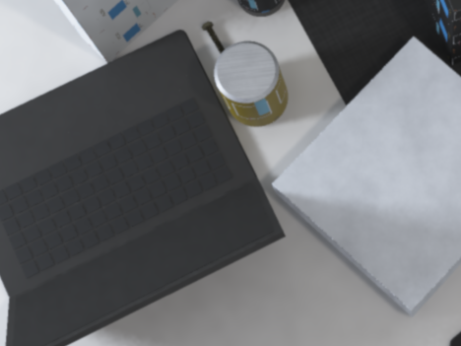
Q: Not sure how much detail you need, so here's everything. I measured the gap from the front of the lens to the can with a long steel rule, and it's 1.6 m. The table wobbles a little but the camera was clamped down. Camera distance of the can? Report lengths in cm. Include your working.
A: Distance = 160.0 cm, as given
No estimate is needed, so the answer is 160.0 cm.
